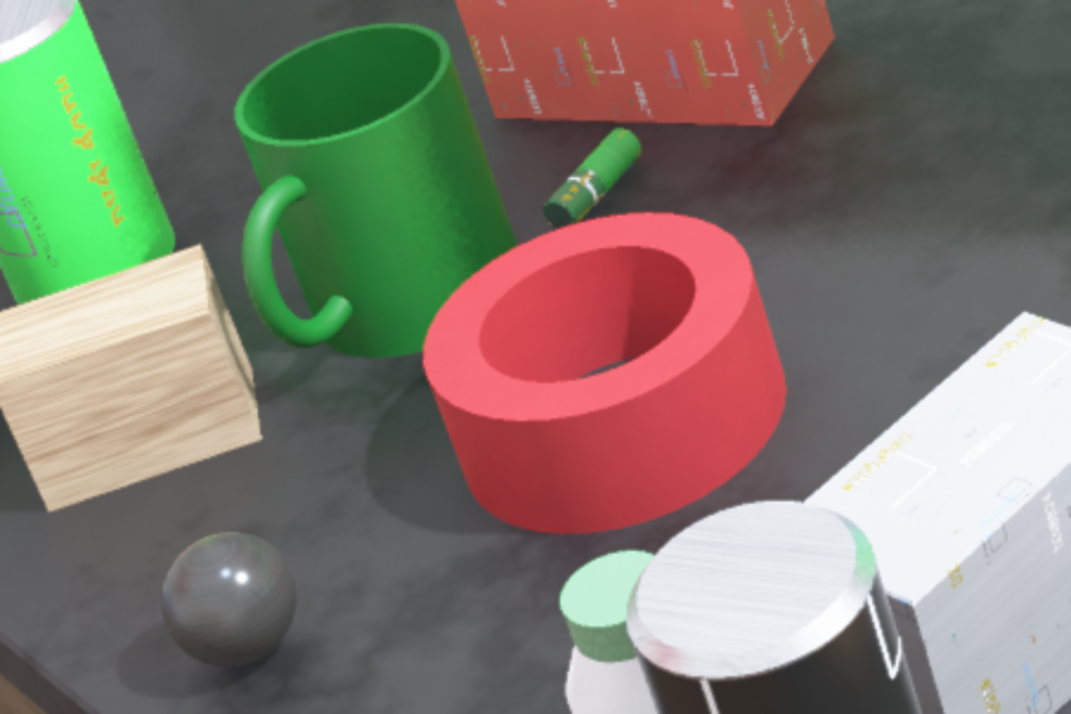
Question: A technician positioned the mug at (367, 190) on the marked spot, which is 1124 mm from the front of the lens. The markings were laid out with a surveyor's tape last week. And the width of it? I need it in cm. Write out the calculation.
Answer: Distance from the camera ≈ 112.4 cm, as given
Edges: (244, 238), (486, 154)
Size in the image = sqrt((486 - 244)^2 + (238 - 154)^2) = 256 px
Focal length ≈ 3140 px
Real size = distance from the camera * size in the image / focal length = 112.4 * 256 / 3140 = 9.2 cm
